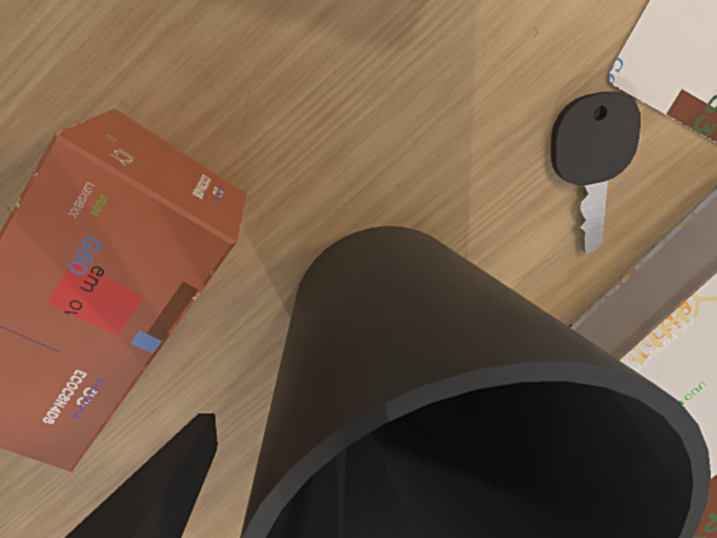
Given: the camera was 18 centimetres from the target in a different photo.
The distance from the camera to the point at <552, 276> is 14.9 centimetres.
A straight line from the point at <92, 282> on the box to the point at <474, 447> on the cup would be 9.8 centimetres long.
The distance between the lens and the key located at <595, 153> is 13 centimetres.
